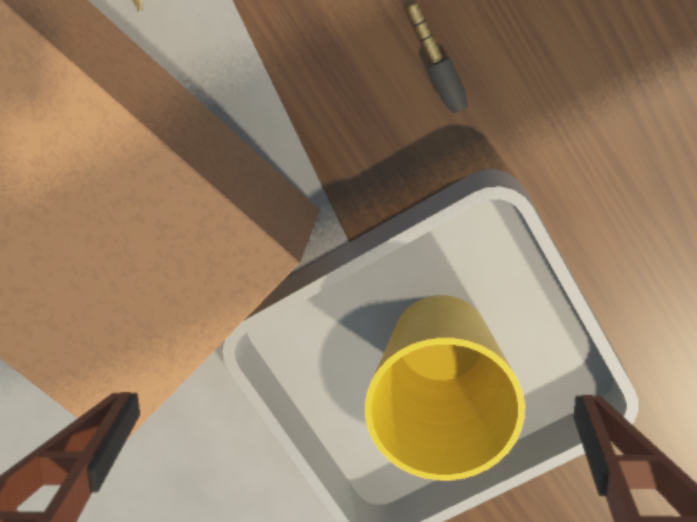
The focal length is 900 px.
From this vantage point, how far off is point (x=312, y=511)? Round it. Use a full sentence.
In camera coordinates, point (x=312, y=511) has a depth of 53 cm.

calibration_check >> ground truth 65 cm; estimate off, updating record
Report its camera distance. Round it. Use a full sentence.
The scene depth at point (x=312, y=511) is 65 cm.

